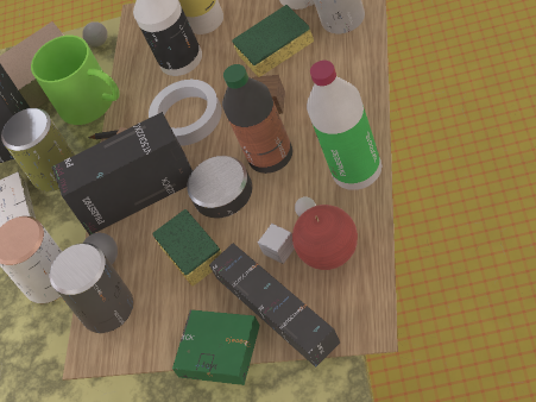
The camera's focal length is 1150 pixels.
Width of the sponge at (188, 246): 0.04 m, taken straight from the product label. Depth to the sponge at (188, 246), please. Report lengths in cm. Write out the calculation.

Real span ≈ 4.0 cm (from the question)
Endpoints: (171, 261), (206, 232)
Apparent span = √((206 − 171)² + (261 − 232)²) = 45 px
Distance = focal length × real span ÷ apparent span = 1150 × 4.0 ÷ 45 = 102.2 cm
